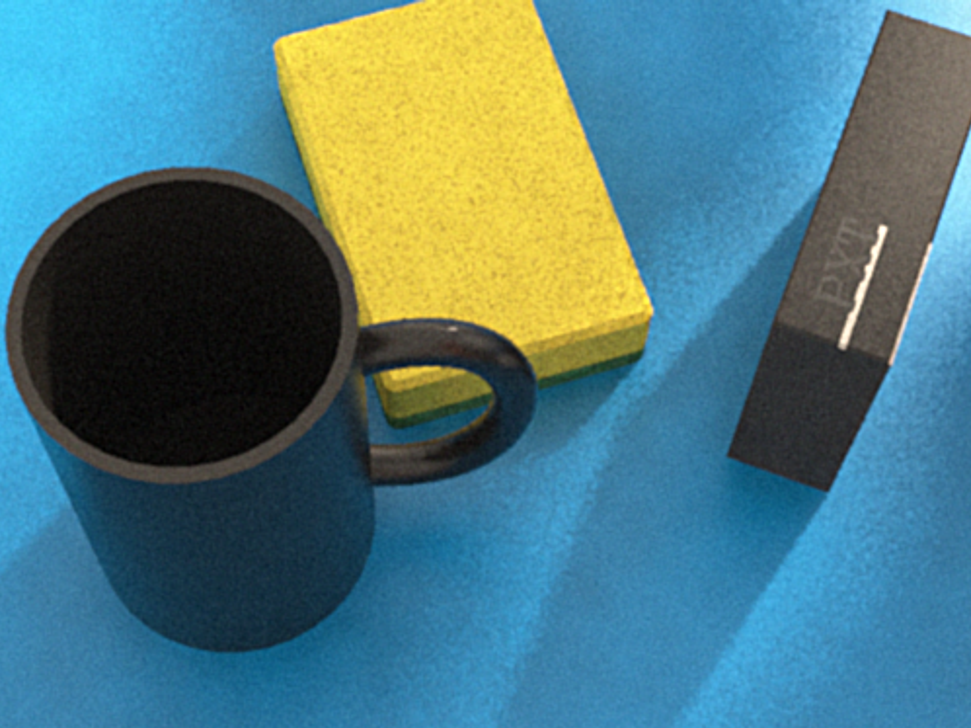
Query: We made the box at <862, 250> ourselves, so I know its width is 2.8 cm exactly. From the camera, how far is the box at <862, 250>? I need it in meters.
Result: 0.464
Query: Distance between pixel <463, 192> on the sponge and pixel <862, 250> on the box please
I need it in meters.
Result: 0.117
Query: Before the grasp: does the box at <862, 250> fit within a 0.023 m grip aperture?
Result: no
